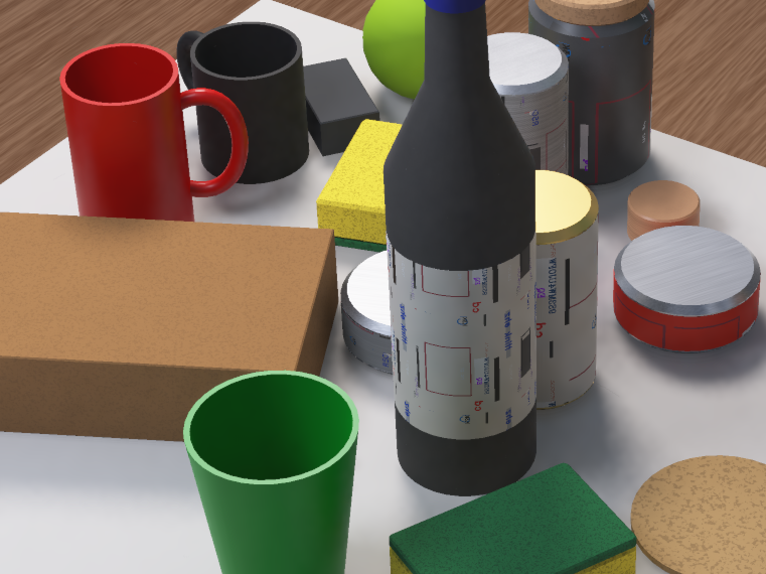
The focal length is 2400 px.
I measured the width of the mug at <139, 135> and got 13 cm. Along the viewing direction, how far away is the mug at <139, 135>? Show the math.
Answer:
Actual span = 13.0 cm (your figure)
Edge pixels: (70, 144), (242, 119)
Span in the image = √((242 - 70)² + (144 - 119)²) = 174 px
Depth = focal length · actual span / span in the image = 2400 · 13.0 / 174 = 179.3 cm
